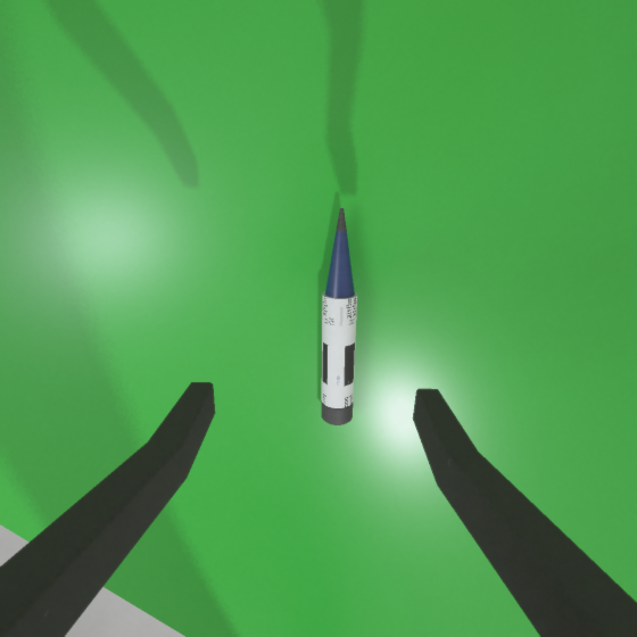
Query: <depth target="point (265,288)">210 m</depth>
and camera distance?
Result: 210 m can't be right. It looks like about 210 millimeters.
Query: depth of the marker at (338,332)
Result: 198 millimeters.
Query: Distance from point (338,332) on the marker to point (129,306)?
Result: 115 millimeters.
